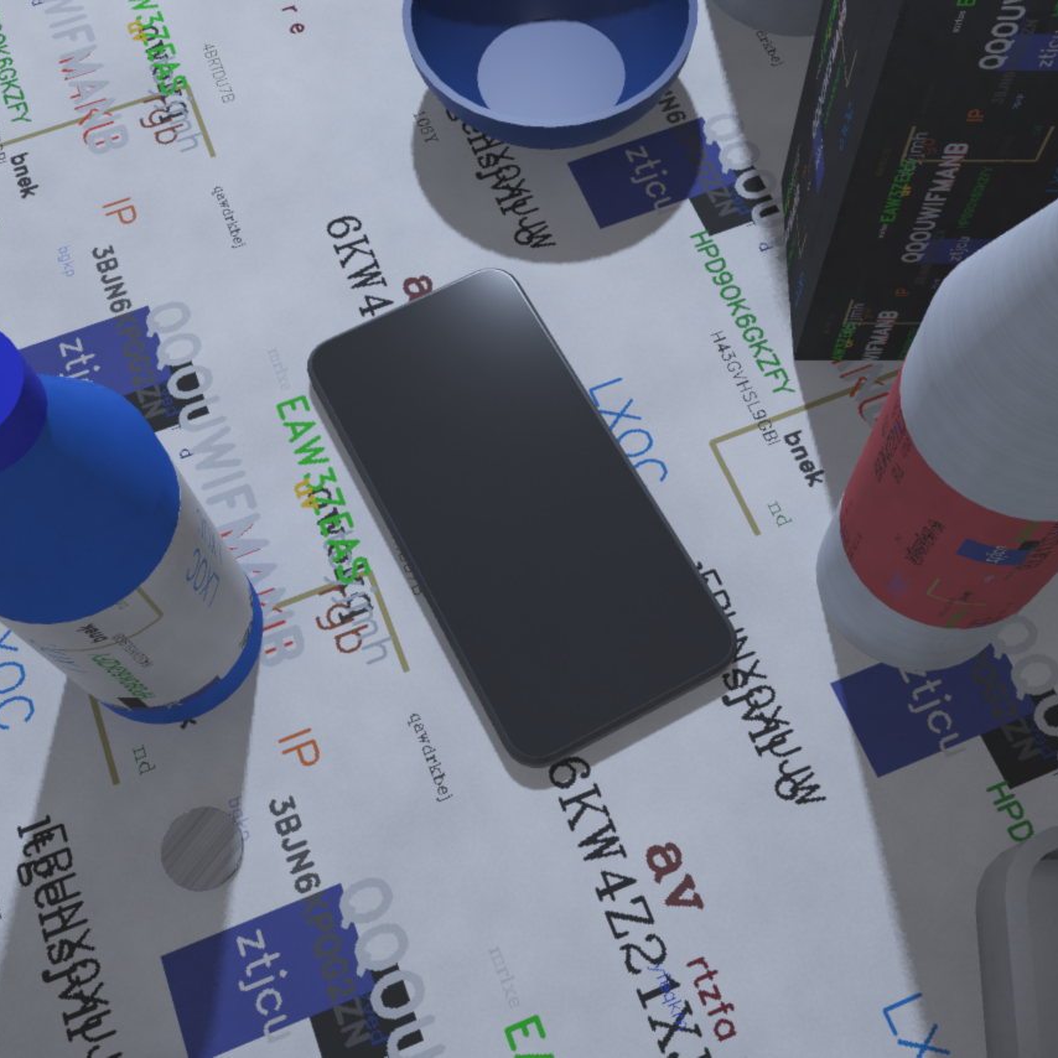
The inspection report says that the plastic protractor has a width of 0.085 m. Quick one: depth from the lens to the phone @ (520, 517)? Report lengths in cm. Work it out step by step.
Real size ≈ 7.7 cm
Opposite edges: (409, 568), (624, 454)
Size in the image = √((624 − 409)² + (568 − 454)²) = 243 px
Focal length ≈ 1320 px
Distance = focal length × real size ÷ size in the image = 1320 × 7.7 ÷ 243 = 41.8 cm
